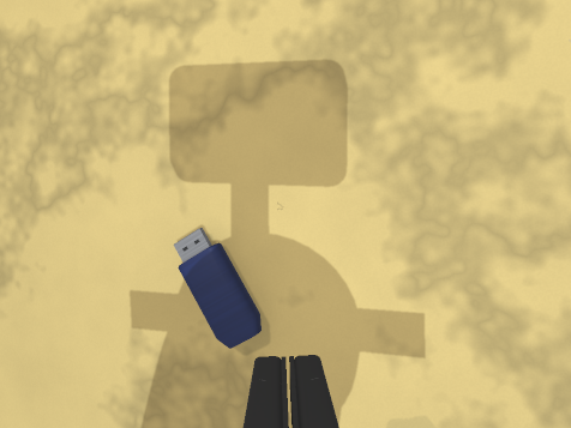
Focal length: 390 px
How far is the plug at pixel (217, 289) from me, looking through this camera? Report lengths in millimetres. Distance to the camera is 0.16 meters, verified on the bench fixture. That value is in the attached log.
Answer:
160
